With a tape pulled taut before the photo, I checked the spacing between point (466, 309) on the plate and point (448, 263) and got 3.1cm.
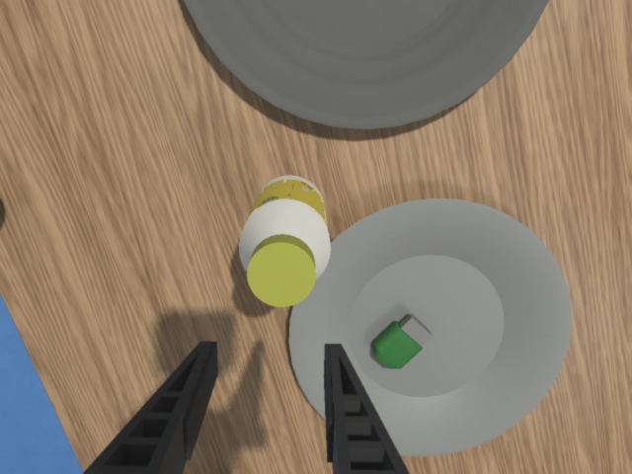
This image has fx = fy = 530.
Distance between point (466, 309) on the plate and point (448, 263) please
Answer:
3.1cm.
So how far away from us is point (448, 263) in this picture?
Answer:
30cm.
